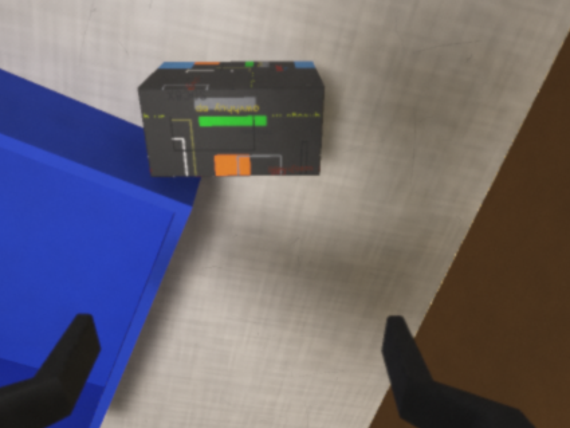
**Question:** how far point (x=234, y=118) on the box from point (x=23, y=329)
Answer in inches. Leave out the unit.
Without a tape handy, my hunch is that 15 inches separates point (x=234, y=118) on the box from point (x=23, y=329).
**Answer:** 9.6

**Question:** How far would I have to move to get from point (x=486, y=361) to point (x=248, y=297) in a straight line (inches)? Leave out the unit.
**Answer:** 25.8

